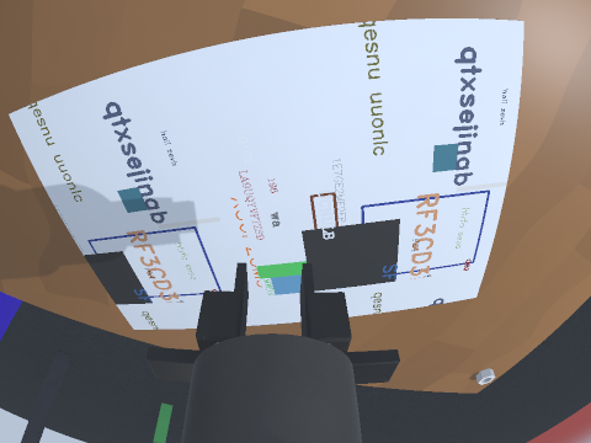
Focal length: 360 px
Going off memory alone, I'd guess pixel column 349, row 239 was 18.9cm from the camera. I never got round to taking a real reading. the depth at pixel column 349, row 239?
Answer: It's roughly 22.6cm from the lens.
